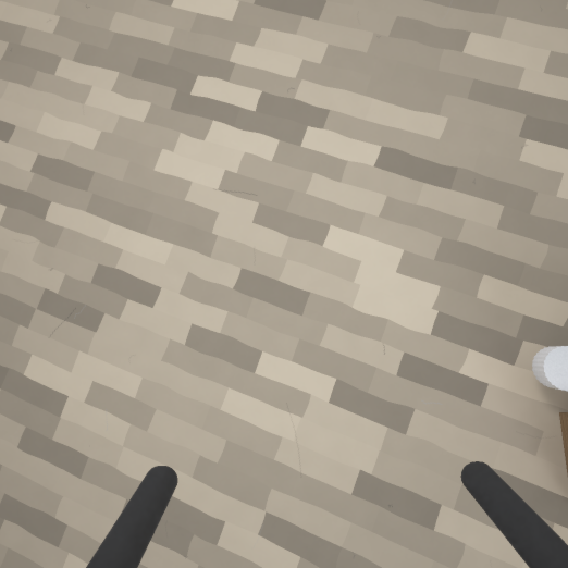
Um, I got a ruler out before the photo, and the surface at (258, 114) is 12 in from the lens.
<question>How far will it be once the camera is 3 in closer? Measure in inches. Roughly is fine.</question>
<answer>9 in</answer>
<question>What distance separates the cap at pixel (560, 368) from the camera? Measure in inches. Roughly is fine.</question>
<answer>9 in</answer>
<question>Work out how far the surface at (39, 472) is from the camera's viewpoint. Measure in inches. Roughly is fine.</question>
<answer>12 in</answer>
